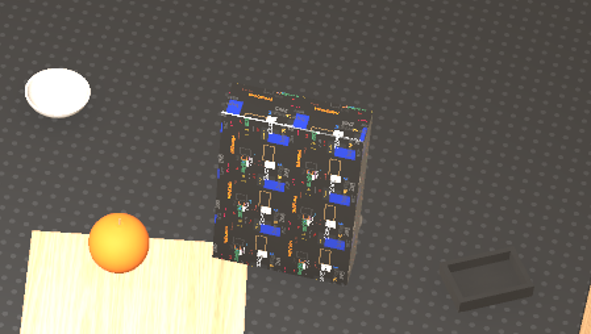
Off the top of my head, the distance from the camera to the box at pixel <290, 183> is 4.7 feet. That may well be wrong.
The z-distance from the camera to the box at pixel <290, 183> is 12.5 feet.
